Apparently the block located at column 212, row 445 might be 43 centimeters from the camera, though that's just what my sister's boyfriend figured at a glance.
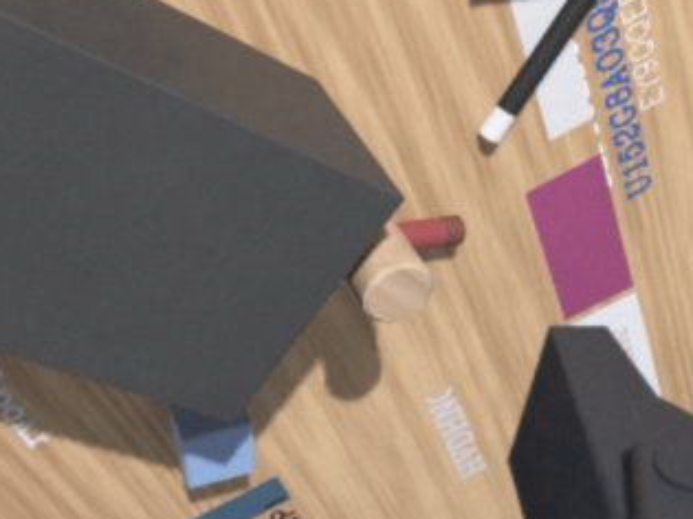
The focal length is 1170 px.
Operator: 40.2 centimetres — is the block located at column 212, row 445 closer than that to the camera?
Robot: No.
